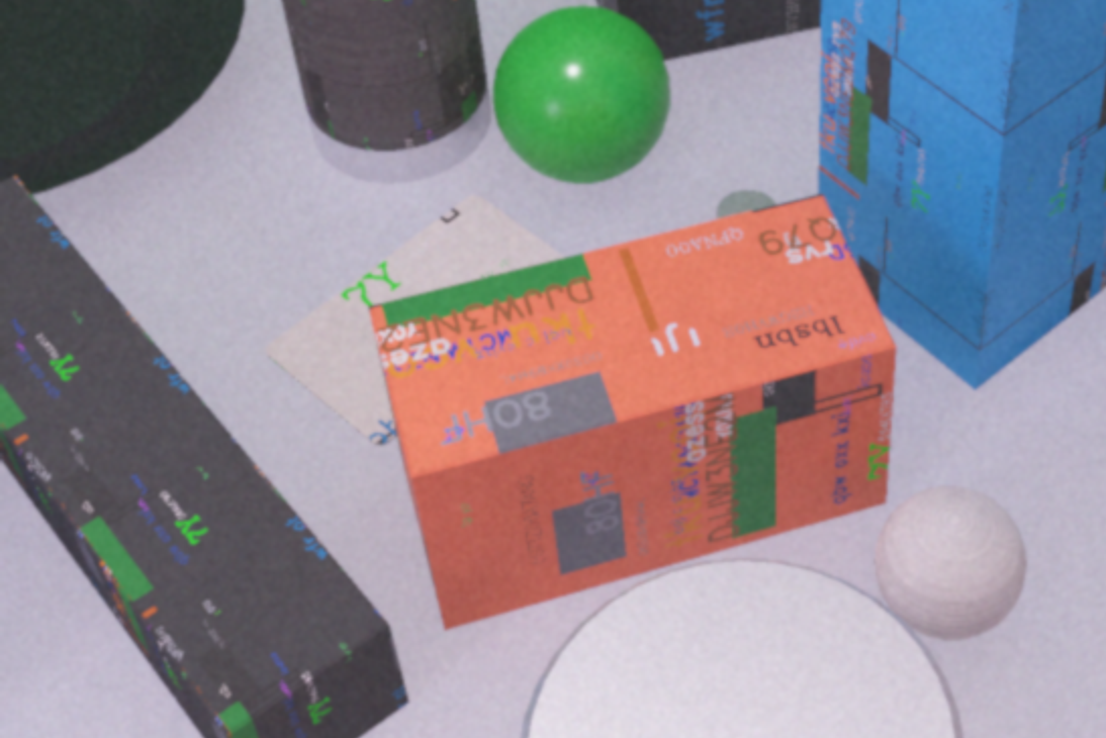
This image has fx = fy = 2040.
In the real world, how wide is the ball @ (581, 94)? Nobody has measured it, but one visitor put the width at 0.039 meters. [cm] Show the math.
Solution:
Depth ≈ 63.5 cm
Edges: (492, 95), (670, 95)
Size in the image = 670 - 492 = 178 px
Real size = depth * size in the image / focal length = 63.5 * 178 / 2040 = 5.5 cm
